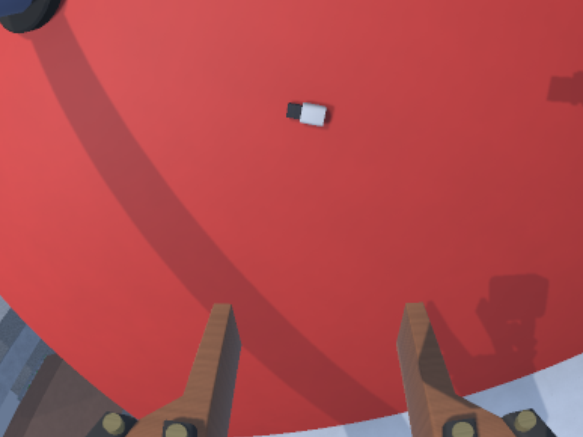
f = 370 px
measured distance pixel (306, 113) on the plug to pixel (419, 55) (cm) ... 10
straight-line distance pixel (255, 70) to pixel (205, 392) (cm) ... 26
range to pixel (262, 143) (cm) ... 32
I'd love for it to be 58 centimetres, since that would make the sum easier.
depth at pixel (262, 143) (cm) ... 32
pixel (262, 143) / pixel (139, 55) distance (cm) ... 14
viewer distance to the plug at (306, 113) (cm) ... 29
